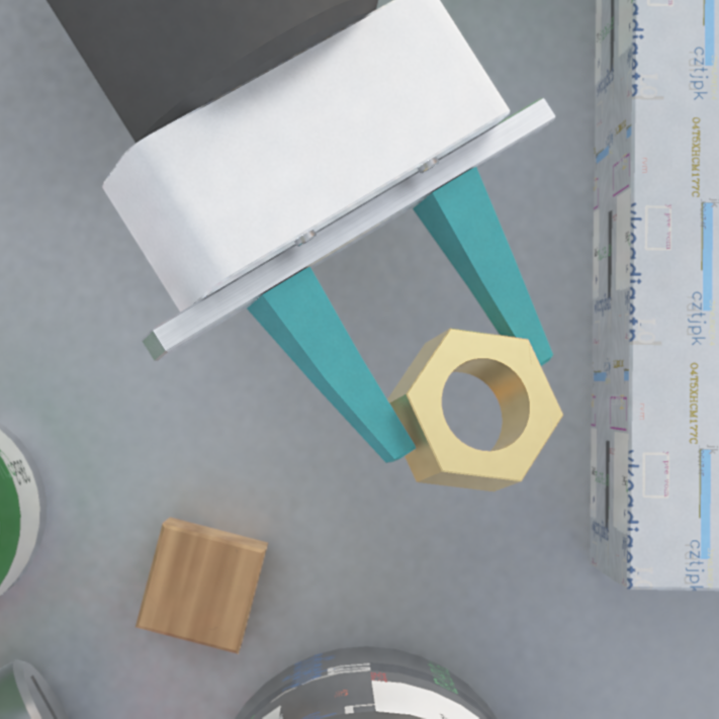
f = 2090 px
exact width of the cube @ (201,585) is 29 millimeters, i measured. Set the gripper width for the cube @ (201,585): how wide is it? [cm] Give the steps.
Real span ≈ 2.9 cm (as stated)
No estimate is needed, so the answer is 2.9 cm.
